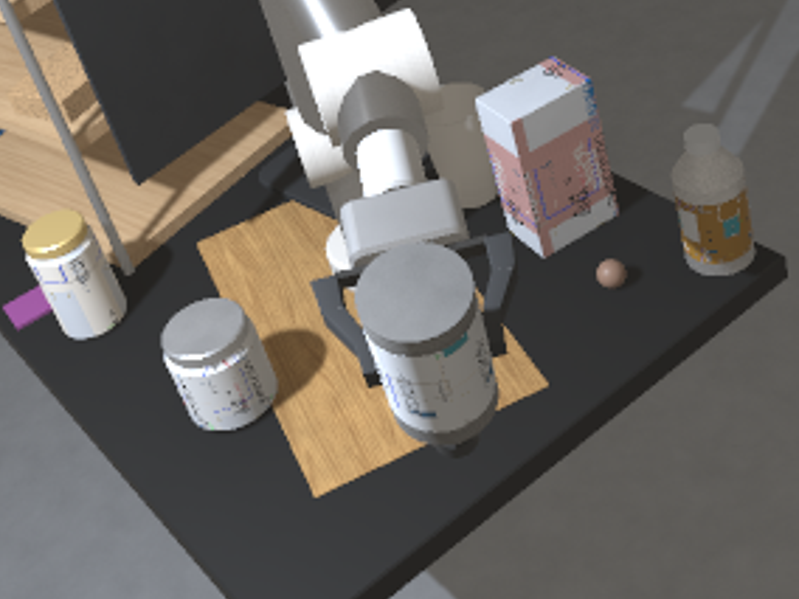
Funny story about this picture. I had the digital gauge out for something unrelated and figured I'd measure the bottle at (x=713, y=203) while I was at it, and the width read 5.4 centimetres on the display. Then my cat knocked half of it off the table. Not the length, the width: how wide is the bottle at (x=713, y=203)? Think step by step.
Actual size = 5.4 cm (from the question)
So the width is 5.4 cm.
